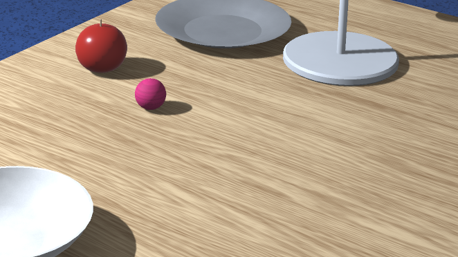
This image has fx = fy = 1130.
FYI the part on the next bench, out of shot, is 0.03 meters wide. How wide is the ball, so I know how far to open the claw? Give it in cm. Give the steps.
Distance ~ 141.6 cm
Edges: (135, 93), (165, 93)
Apparent span = 165 - 135 = 30 px
True span = distance * apparent span / focal length = 141.6 * 30 / 1130 = 3.8 cm
